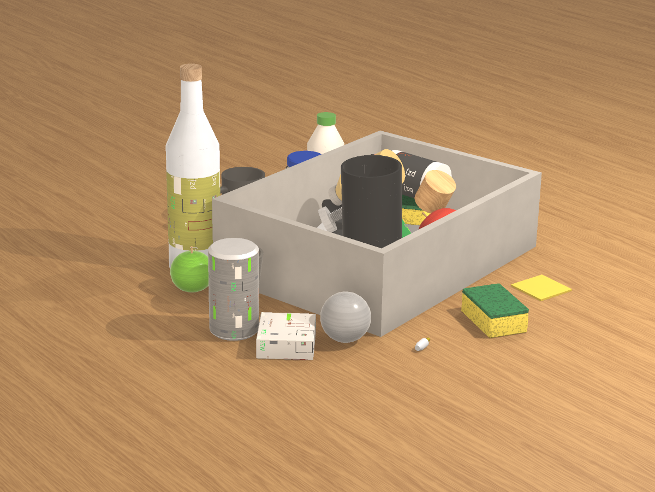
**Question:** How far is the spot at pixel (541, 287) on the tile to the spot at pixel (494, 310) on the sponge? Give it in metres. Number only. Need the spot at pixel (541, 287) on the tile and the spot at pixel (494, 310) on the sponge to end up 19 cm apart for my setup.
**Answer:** 0.17

